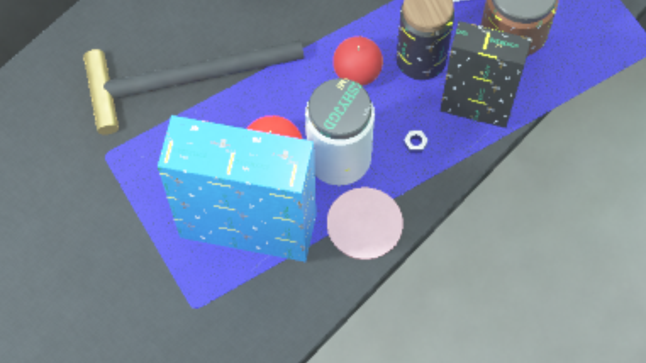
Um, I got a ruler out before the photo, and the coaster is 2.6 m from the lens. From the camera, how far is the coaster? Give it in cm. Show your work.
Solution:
Distance from the camera = 260.0 cm (given)
Answer: 260.0 cm
